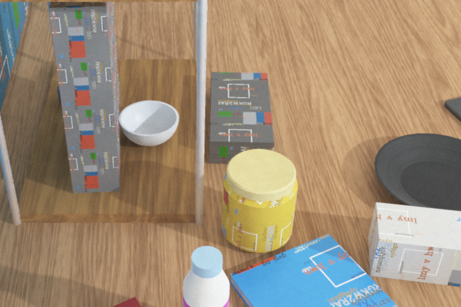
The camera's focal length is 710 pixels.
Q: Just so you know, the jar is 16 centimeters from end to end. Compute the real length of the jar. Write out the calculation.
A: Real size = 16.0 cm, as given
Answer: 16.0 cm
